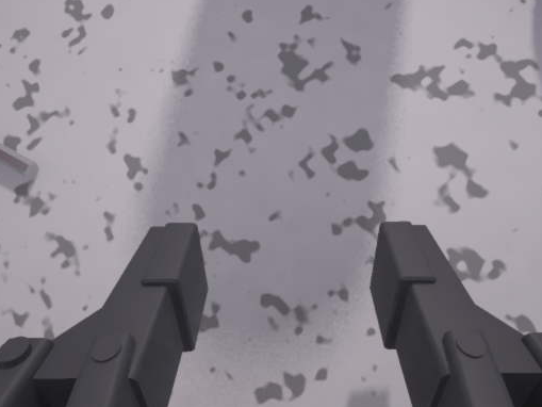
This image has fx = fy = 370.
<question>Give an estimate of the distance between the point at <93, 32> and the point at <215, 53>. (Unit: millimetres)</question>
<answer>about 52mm</answer>
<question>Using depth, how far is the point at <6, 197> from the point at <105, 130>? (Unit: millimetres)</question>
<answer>about 44mm</answer>
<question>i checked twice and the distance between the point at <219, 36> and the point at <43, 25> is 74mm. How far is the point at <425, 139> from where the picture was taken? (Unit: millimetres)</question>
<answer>about 125mm</answer>
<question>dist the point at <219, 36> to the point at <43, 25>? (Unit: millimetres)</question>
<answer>74mm</answer>
